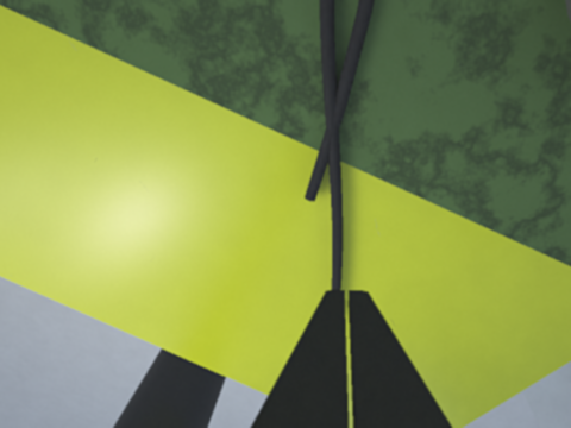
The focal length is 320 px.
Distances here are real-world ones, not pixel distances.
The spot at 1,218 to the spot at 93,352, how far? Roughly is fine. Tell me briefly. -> Close to 80 inches.
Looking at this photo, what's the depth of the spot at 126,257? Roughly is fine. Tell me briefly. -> Depth: 9 inches.
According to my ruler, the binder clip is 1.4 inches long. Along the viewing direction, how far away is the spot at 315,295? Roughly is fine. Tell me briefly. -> 8 inches, roughly.
